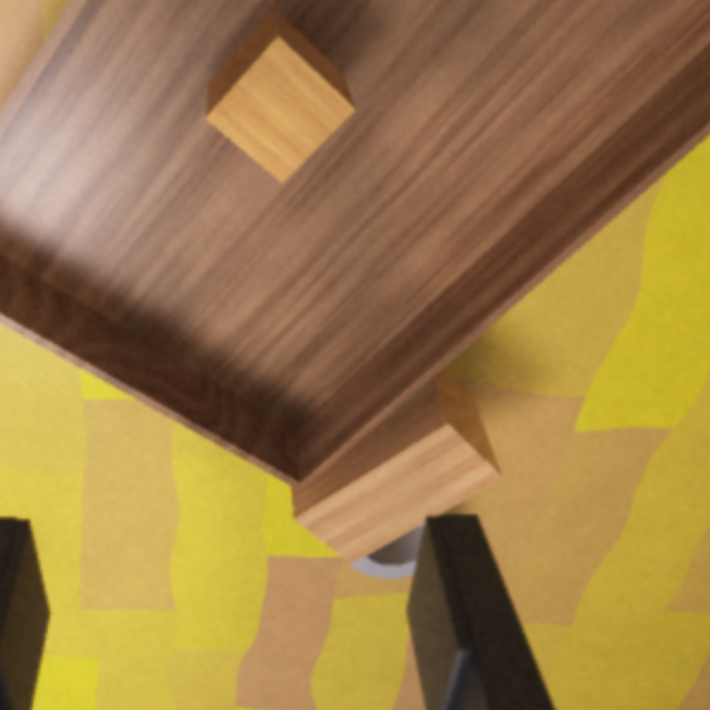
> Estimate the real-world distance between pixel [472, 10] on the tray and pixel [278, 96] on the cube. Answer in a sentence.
Pixel [472, 10] on the tray and pixel [278, 96] on the cube are 7.3 centimeters apart.
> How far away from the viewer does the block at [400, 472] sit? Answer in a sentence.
Relative to the camera, the block at [400, 472] sits at a depth of 33 centimeters.
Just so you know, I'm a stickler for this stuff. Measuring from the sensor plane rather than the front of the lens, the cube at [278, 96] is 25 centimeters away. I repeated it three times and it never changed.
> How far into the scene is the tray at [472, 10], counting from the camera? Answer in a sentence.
The distance between the lens and the tray at [472, 10] is 27.6 centimeters.
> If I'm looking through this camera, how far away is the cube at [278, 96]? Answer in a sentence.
The distance from the camera to the cube at [278, 96] is 25 centimeters.
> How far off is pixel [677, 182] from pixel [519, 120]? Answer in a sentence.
Pixel [519, 120] and pixel [677, 182] are 7 centimeters apart.
